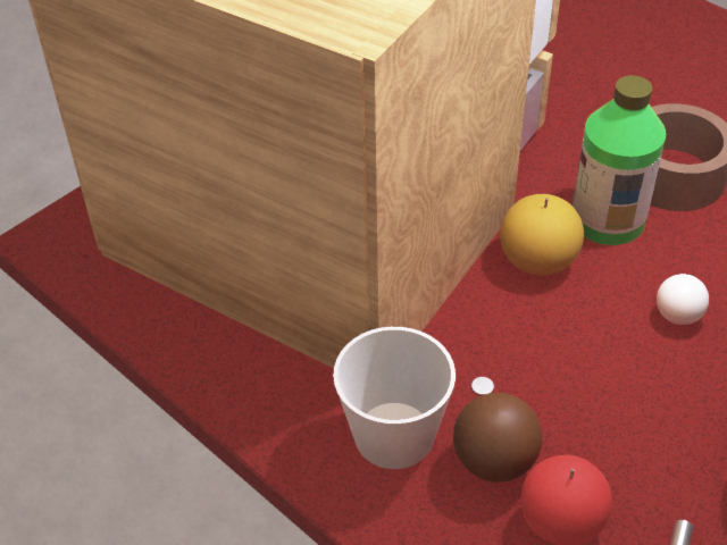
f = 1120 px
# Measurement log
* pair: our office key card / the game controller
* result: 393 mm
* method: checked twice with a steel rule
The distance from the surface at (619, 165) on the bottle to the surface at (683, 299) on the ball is 125 mm.
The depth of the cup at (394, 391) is 895 mm.
